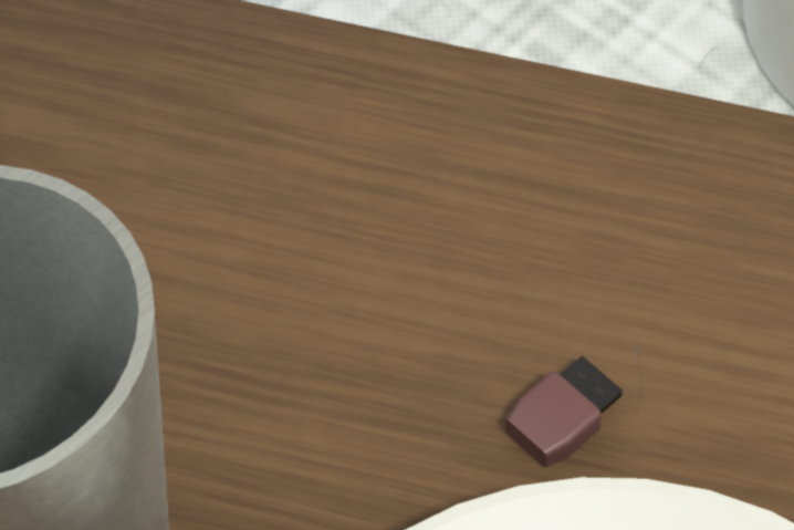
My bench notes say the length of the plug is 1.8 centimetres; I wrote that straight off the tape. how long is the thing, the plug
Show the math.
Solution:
Actual size = 1.8 cm (as stated)
No estimate is needed, so the answer is 1.8 cm.
